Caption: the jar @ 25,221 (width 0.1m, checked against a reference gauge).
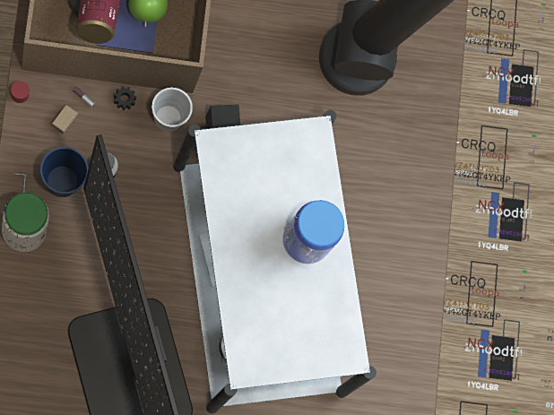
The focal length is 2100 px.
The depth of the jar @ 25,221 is 4.79m.
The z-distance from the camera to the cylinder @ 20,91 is 5.04m.
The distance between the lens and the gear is 5.07m.
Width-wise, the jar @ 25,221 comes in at 0.1m.
